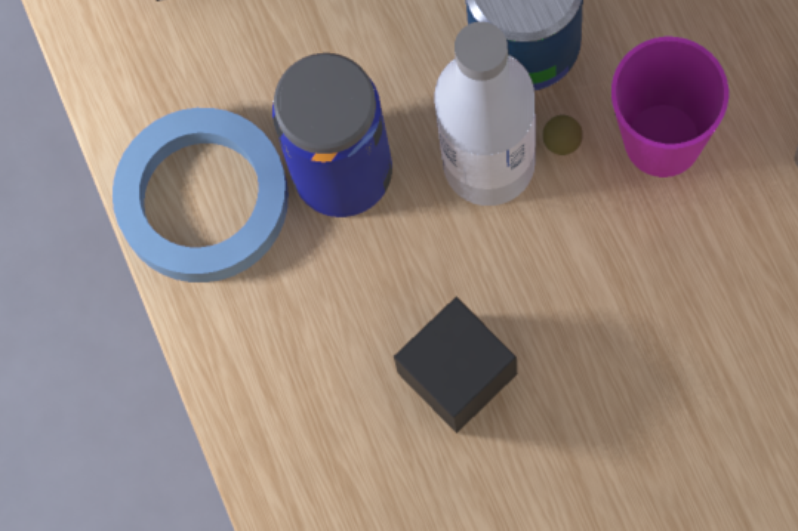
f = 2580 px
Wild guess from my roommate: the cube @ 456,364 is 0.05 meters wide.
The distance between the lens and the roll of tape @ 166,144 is 1.66 meters.
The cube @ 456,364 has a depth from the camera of 1.57 meters.
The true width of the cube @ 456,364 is 0.06 meters.
